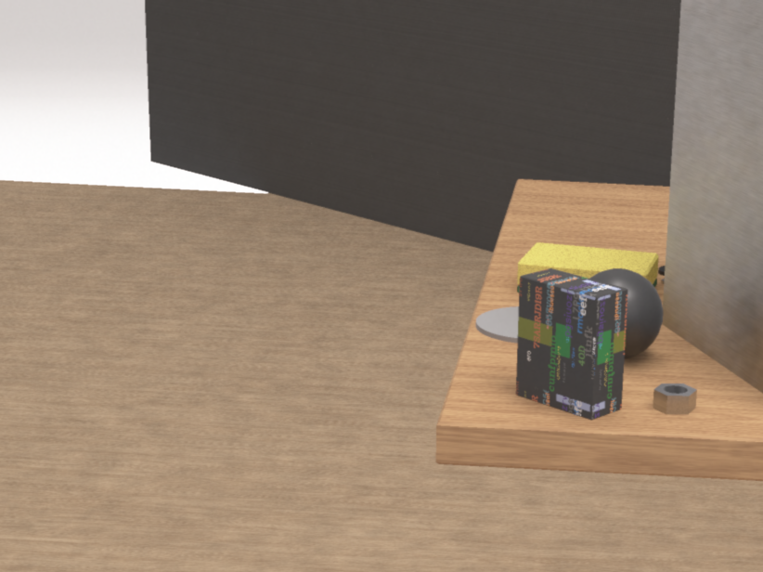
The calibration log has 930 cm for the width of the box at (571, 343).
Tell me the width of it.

About 7.4 cm, going by the photo. Is 930 cm a typo?

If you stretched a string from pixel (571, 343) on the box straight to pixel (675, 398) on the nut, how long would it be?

around 8.1 cm

